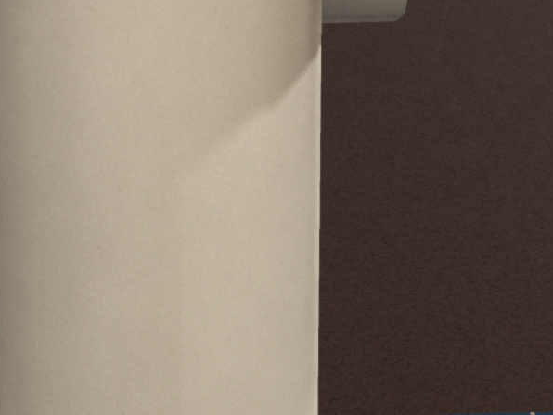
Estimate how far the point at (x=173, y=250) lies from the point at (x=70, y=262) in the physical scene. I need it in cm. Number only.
2.4
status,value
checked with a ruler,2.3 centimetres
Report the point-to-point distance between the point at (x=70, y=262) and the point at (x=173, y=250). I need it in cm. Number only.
2.3
